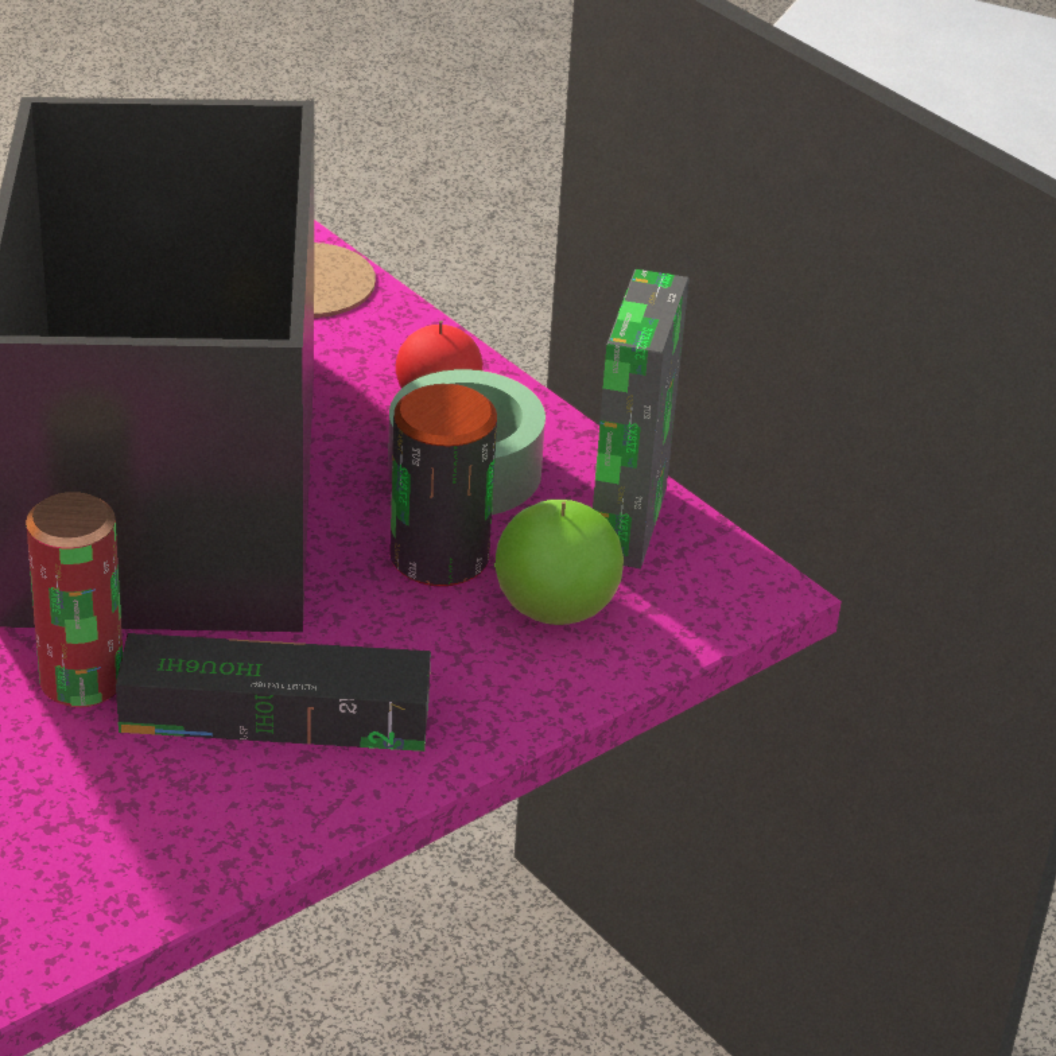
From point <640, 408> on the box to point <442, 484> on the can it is 0.13 m.
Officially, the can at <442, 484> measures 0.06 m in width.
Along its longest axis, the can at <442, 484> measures 0.12 m.
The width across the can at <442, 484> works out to 0.06 m.
